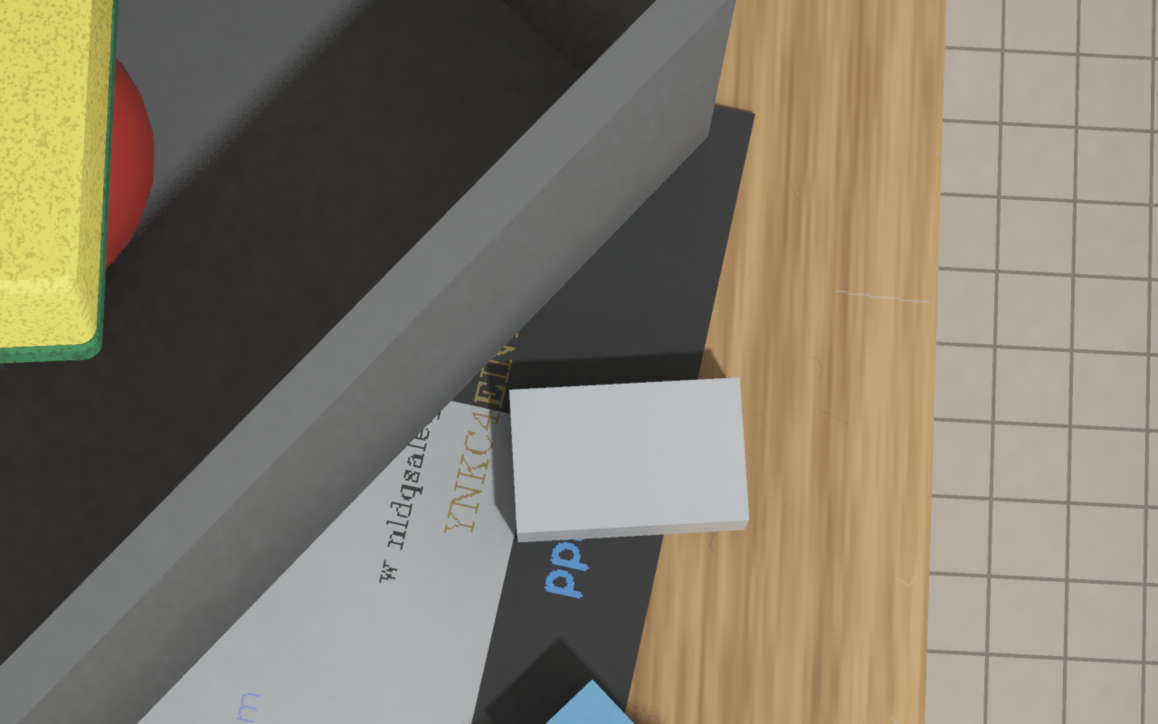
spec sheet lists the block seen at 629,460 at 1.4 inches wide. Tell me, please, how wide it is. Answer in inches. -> 1.4 inches
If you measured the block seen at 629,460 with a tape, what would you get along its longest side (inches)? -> around 2.1 inches
